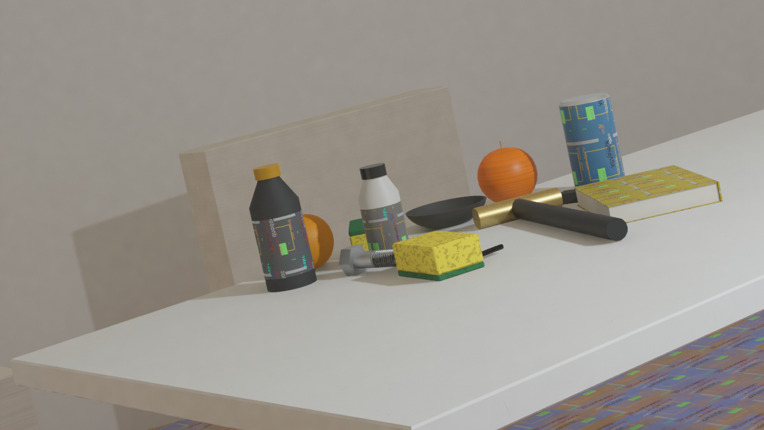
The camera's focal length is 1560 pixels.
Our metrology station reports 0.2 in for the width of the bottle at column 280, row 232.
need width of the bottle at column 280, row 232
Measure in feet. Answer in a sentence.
Roughly 0.2 feet. The 0.2 in figure must have the wrong number or unit.
